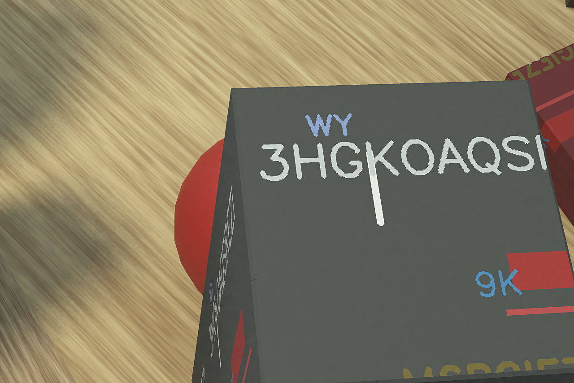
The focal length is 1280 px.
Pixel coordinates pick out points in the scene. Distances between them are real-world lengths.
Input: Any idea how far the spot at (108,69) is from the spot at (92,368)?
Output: 12.9 cm
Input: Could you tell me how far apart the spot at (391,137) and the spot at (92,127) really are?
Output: 23.8 cm
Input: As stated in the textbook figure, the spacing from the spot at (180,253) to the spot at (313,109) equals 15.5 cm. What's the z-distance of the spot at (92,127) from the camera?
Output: 47.4 cm
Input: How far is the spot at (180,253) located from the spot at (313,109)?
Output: 15.5 cm
